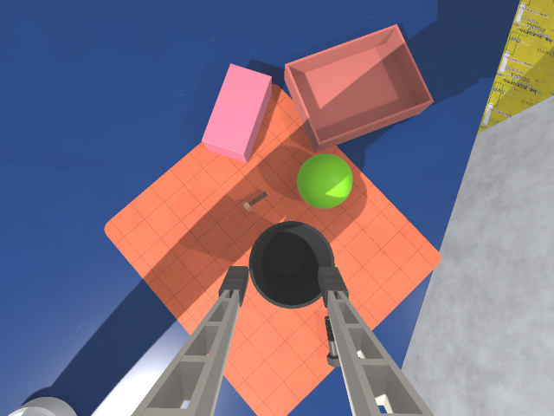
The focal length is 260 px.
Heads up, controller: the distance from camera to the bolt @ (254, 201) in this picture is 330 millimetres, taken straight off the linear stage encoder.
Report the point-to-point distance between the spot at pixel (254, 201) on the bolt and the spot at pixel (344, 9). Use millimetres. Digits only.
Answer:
310
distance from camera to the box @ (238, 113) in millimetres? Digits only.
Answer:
312
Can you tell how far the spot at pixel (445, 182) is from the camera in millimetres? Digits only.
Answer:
344
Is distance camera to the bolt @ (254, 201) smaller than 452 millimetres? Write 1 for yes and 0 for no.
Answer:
1
